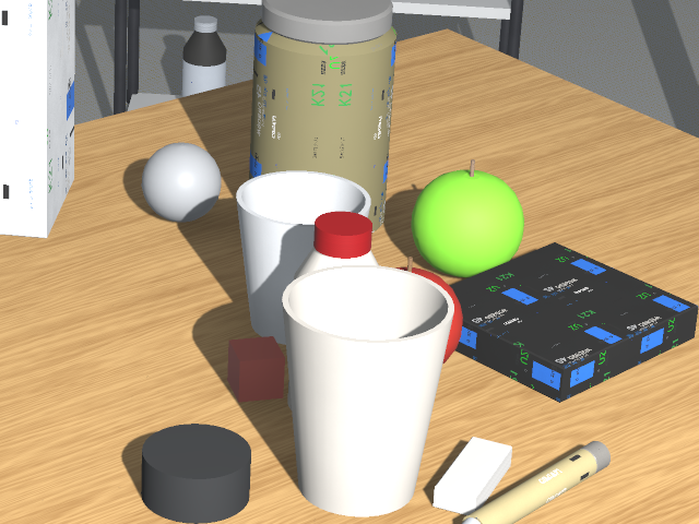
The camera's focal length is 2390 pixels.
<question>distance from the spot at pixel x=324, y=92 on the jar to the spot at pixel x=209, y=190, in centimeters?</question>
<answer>10.4 centimeters.</answer>
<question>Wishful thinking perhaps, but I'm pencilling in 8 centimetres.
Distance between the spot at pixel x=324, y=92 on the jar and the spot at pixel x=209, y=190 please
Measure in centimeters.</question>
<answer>10.4 centimeters.</answer>
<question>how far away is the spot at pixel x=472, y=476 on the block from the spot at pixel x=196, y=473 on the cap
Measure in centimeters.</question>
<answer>14.1 centimeters.</answer>
